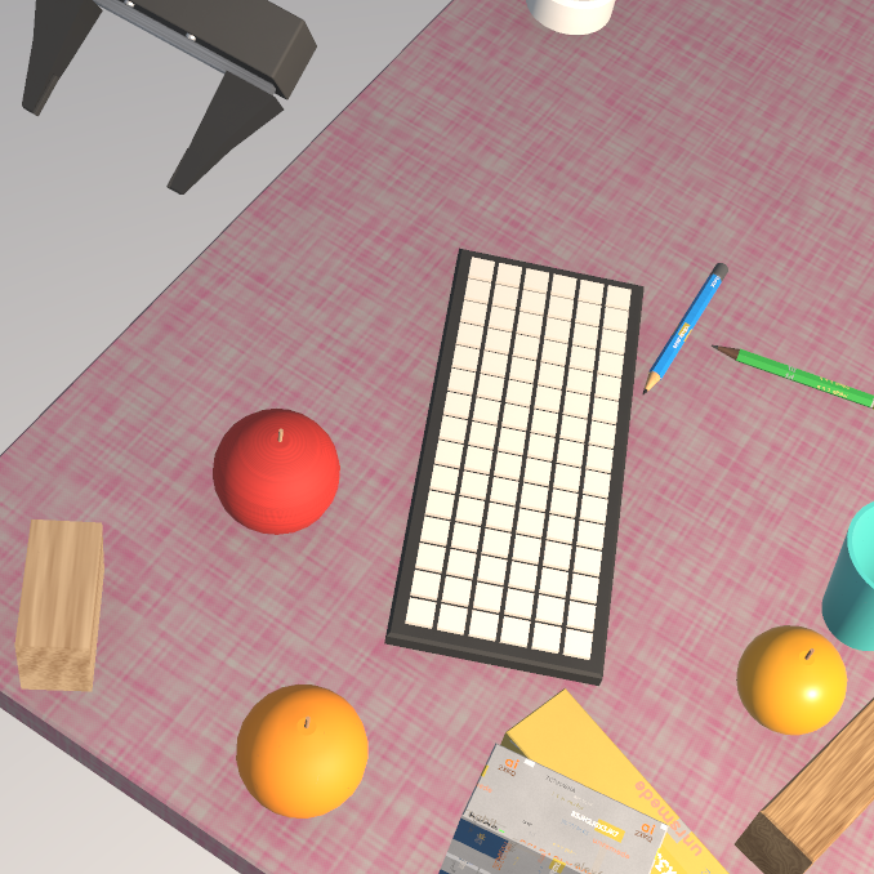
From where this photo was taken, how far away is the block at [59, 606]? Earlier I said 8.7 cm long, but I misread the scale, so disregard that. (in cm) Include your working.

Physical size ≈ 9.4 cm
Edges: (51, 689), (68, 521)
Size in pixels = √((68 - 51)² + (689 - 521)²) = 169 px
Focal length ≈ 1740 px
Depth = focal length · physical size / size in pixels = 1740 · 9.4 / 169 = 96.8 cm
